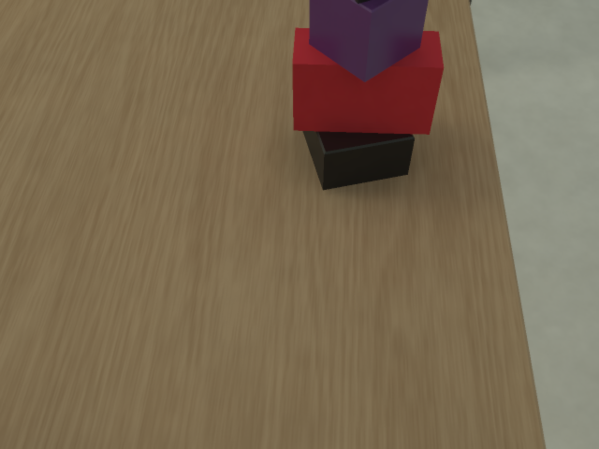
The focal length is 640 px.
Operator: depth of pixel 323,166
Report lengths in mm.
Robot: around 386 mm
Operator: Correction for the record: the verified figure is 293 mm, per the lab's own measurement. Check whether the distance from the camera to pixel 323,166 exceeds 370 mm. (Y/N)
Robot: N
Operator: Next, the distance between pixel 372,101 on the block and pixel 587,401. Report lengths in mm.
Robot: around 716 mm
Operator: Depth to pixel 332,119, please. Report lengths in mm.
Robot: around 287 mm
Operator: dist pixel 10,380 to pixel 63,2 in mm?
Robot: around 254 mm
